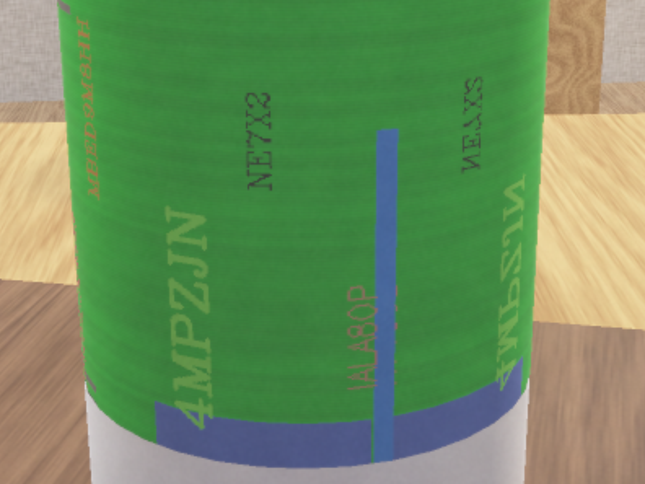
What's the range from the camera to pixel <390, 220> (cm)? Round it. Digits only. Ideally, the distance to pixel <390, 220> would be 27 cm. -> 22
